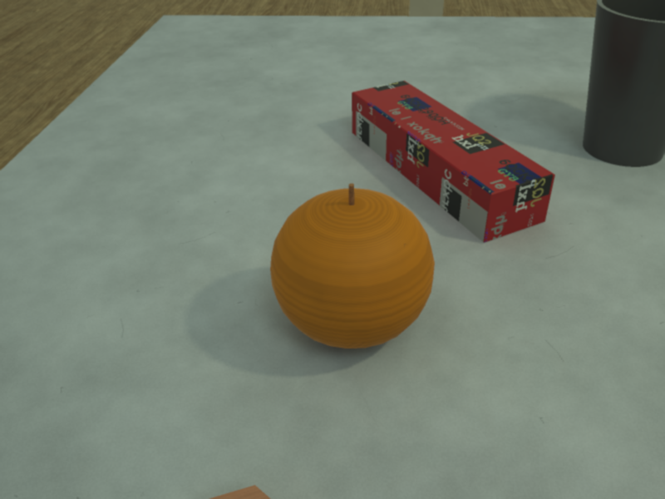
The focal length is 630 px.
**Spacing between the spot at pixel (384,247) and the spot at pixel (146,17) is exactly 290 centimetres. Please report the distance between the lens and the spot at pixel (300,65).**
49.9 centimetres.

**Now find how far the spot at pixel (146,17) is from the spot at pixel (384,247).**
290 centimetres.

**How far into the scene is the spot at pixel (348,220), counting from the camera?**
21.8 centimetres.

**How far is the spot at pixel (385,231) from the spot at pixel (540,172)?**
11.9 centimetres.

